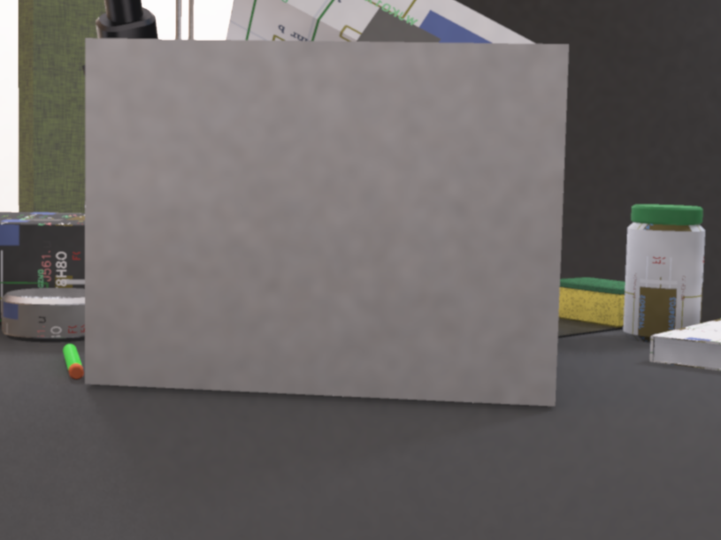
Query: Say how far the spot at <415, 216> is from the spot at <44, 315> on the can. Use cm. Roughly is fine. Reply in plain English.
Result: Around 36 centimetres.
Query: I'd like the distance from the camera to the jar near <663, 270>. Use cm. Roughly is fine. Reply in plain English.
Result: About 100 centimetres.
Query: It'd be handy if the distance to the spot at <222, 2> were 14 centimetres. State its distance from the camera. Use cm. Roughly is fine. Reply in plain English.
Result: Roughly 386 centimetres.
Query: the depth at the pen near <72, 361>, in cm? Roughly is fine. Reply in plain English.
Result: 81 centimetres from the camera.
